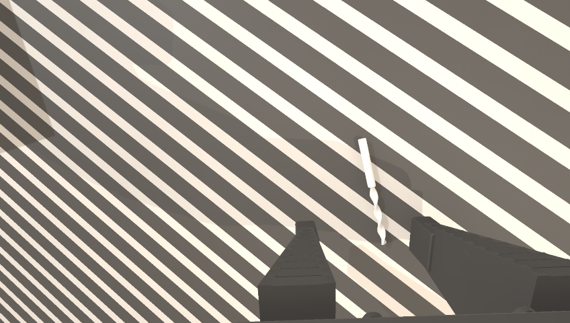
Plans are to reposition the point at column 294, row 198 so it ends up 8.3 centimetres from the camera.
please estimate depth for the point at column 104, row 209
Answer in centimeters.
~16.6 centimetres.
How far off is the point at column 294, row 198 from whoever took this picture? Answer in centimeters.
~13.1 centimetres.
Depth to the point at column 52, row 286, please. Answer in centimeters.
~19.4 centimetres.
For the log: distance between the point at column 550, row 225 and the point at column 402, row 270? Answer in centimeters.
~6.7 centimetres.
